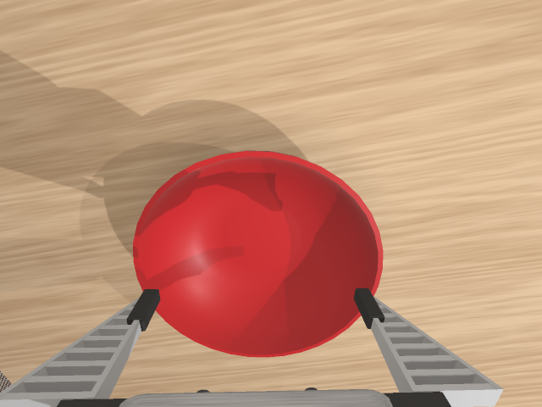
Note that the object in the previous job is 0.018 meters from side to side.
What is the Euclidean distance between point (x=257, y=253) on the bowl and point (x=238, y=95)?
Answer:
0.116 meters
